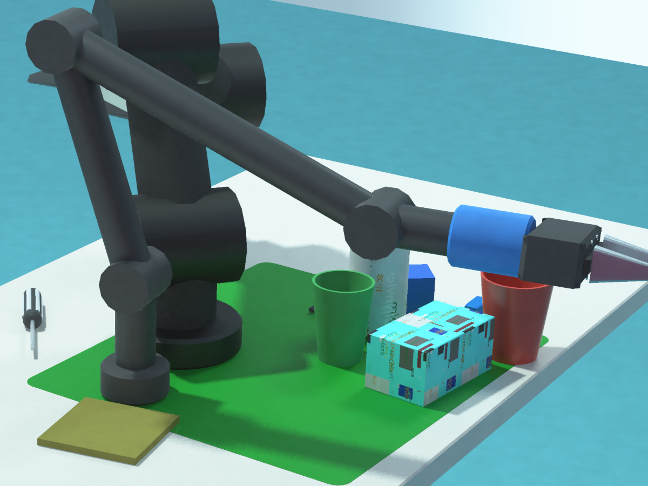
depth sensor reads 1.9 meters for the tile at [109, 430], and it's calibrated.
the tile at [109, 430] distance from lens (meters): 1.9
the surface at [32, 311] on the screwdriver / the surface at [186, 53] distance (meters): 0.34
